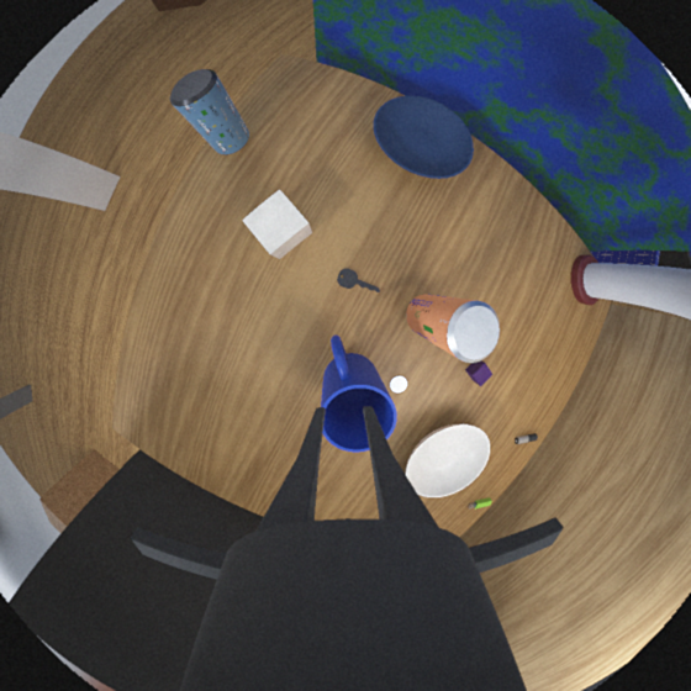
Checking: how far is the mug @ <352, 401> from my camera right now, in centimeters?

34.7 cm

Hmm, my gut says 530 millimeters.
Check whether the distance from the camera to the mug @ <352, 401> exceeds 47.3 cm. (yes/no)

no

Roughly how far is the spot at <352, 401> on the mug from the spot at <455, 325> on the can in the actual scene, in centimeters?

19.3 cm

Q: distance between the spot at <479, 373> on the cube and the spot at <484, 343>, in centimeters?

14.5 cm

